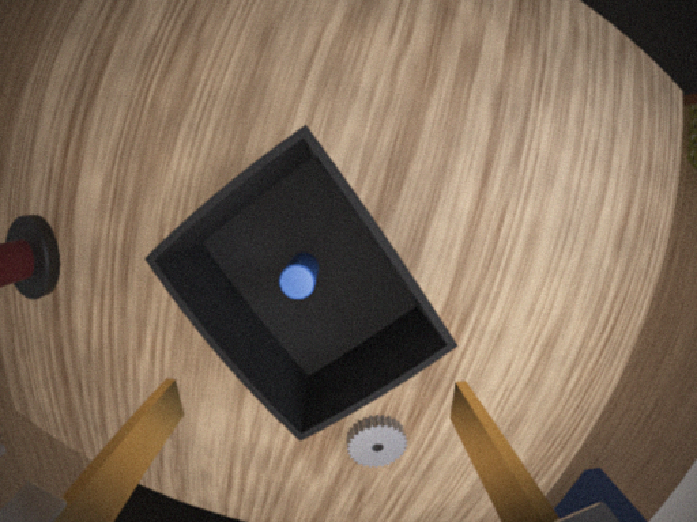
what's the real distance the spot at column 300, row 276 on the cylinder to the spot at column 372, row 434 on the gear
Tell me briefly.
Estimated: 0.17m.
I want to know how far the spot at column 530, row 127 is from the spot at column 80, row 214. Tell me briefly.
My estimate is 0.42m.
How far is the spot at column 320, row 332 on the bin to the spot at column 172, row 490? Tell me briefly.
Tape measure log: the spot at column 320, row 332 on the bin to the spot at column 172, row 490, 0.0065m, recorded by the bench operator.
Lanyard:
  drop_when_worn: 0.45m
It looks closer to 0.31m, so I'd double-check that 0.0065m.
